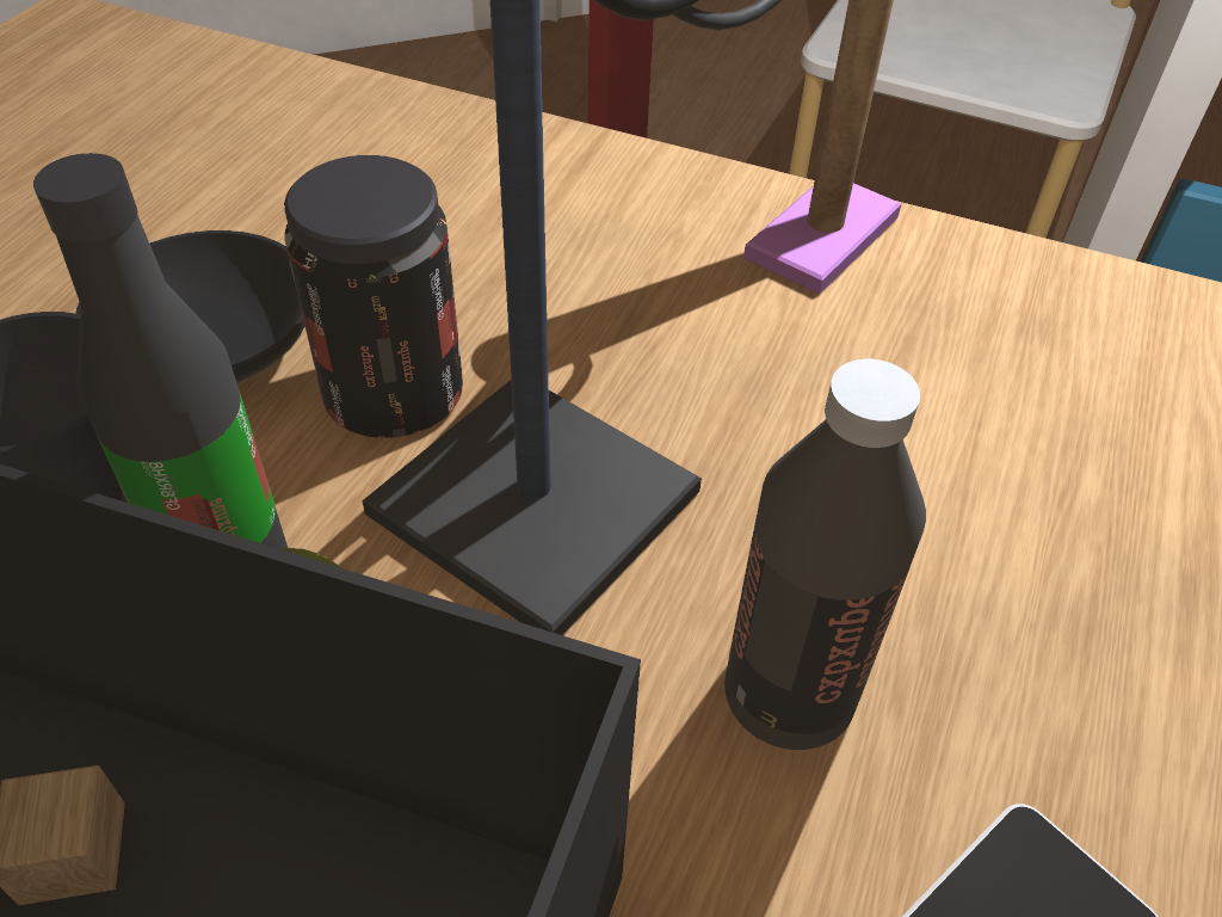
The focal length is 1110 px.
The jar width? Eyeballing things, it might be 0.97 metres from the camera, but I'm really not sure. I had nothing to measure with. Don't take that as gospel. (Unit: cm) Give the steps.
Depth ≈ 56.6 cm
Opposite edges: (303, 313), (451, 278)
Apparent size = √((451 − 303)² + (313 − 278)²) = 152 px
Real size = depth × apparent size / focal length = 56.6 × 152 / 1110 = 7.8 cm
